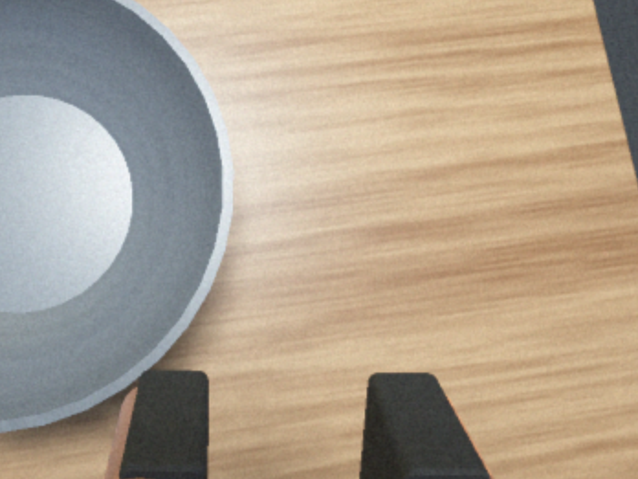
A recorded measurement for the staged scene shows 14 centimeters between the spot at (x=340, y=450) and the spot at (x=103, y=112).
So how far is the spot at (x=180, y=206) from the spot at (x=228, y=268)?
3 centimeters

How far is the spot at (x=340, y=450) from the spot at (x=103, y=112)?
14 centimeters

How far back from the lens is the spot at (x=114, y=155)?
22 centimeters

